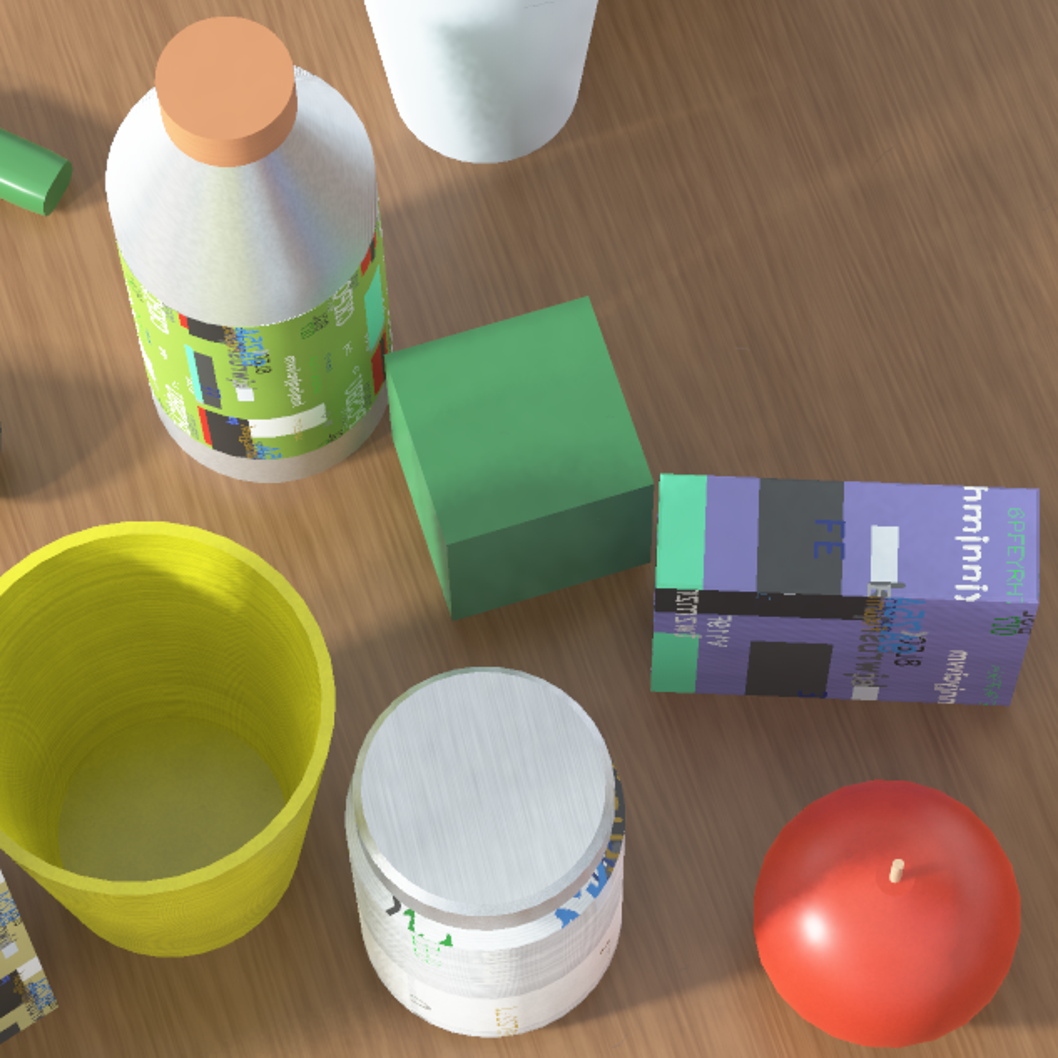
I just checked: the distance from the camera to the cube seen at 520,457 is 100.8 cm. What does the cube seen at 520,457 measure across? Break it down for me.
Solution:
Depth = 100.8 cm (from the question)
Endpoints: (410, 490), (632, 424)
Apparent size = √((632 - 410)² + (490 - 424)²) = 232 px
Focal length ≈ 4250 px
Real size = depth × apparent size / focal length = 100.8 × 232 / 4250 = 5.5 cm
